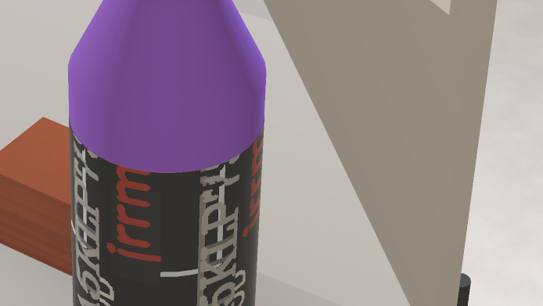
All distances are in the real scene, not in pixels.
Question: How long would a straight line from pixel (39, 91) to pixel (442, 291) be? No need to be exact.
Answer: approx. 24 cm

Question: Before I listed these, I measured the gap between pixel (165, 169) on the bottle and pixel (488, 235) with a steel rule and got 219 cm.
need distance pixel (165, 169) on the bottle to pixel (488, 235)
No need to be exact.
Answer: 219 cm

